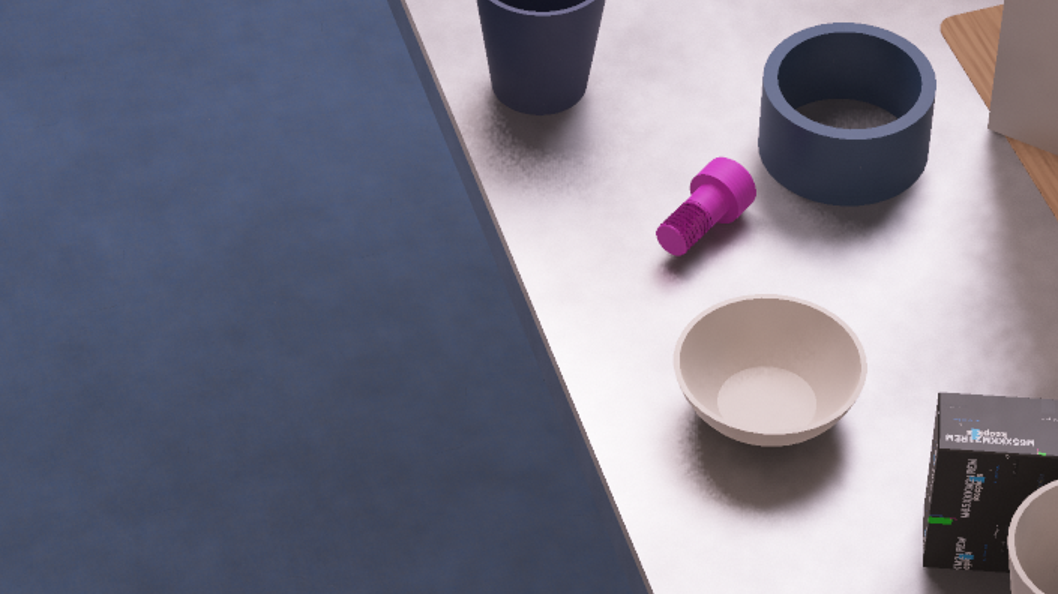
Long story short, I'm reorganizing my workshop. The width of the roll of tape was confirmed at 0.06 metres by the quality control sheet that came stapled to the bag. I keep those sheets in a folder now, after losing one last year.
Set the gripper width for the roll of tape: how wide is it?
0.06 metres
